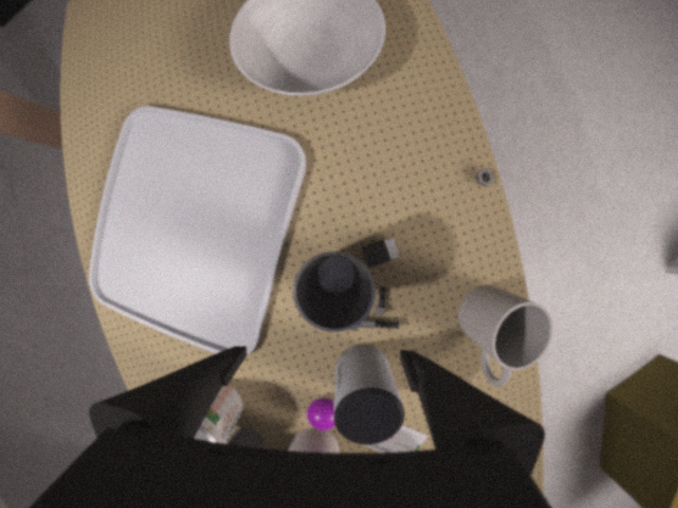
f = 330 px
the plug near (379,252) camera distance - 36.7 cm.
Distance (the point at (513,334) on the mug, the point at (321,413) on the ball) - 25.1 cm.
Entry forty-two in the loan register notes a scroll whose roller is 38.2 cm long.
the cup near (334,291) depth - 38.6 cm.
